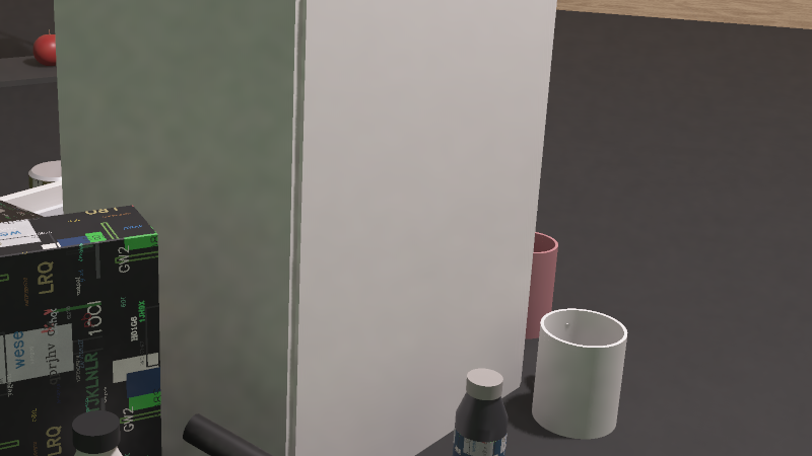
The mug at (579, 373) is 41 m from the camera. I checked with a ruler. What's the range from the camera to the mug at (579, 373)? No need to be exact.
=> 41 m can't be right. It looks like about 41 inches.
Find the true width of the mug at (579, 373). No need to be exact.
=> 3 inches
